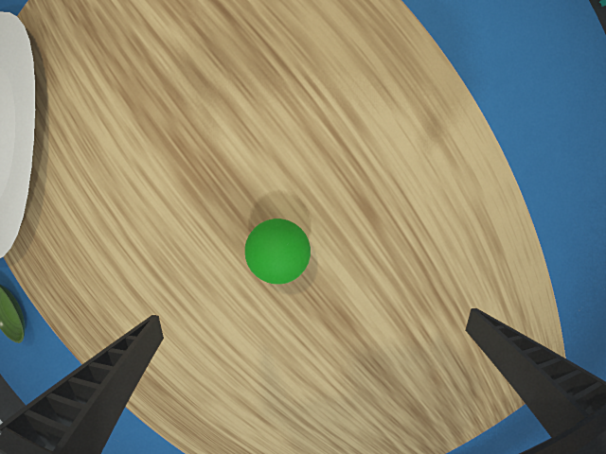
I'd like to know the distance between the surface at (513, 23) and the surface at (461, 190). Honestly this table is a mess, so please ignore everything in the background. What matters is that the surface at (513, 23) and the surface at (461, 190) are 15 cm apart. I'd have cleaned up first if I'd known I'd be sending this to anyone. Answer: 15 cm
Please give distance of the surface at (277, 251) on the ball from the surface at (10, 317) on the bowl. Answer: 37.7 cm
